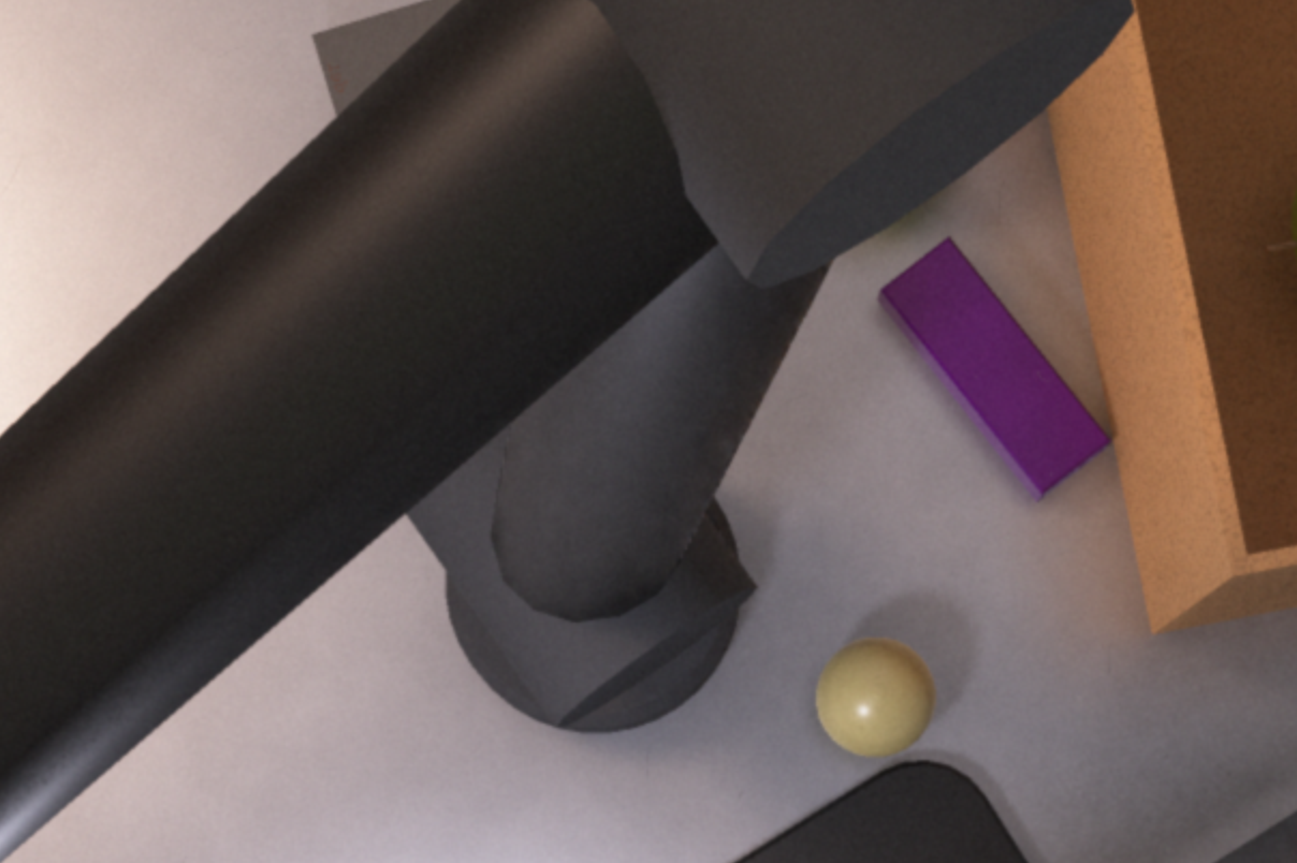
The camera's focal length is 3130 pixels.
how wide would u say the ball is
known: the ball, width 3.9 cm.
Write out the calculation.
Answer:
Physical span = 3.9 cm (your figure)
There's nothing to calculate: the width is 3.9 cm.
